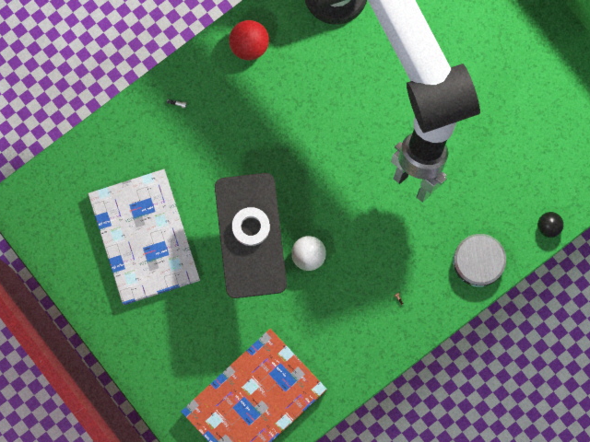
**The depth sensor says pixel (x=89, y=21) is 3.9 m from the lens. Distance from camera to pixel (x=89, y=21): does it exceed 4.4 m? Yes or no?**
no

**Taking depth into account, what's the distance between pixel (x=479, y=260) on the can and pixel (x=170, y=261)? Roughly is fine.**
0.5 m

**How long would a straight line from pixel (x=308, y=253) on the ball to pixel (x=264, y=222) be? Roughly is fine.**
0.1 m

